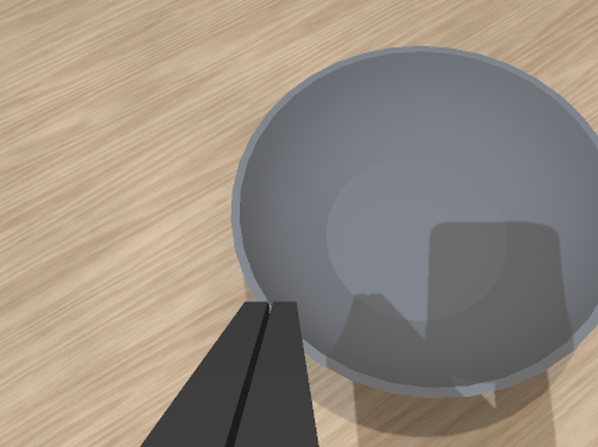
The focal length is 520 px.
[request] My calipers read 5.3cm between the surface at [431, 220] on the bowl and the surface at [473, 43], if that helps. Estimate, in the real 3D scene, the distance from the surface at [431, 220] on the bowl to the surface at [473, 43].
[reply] 5.3cm.
